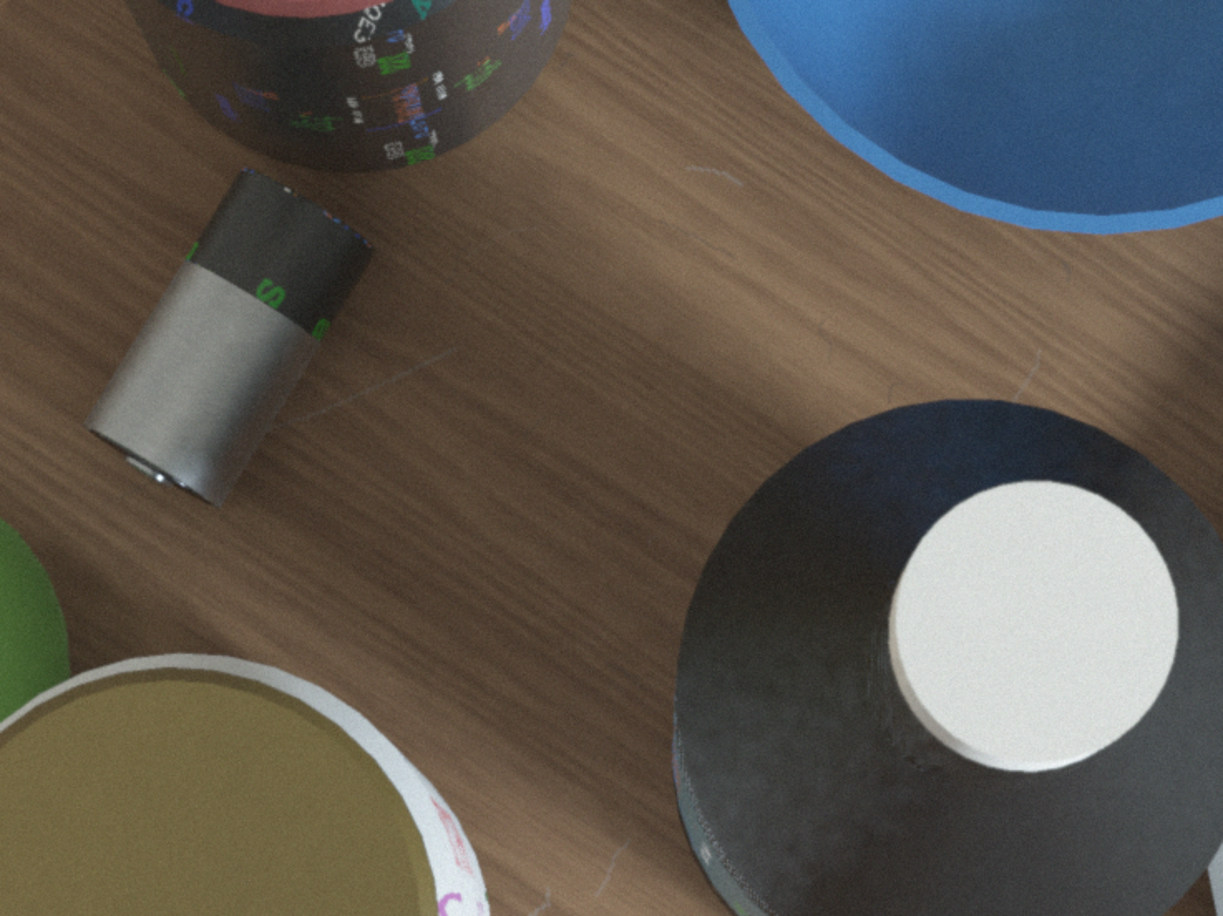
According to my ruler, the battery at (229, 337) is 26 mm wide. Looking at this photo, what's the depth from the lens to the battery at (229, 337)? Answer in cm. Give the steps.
Actual size = 2.6 cm (from the question)
Edge pixels: (161, 297), (298, 381)
Apparent size = √((298 − 161)² + (381 − 297)²) = 161 px
Focal length ≈ 5060 px
Depth = focal length × actual size / apparent size = 5060 × 2.6 / 161 = 81.7 cm
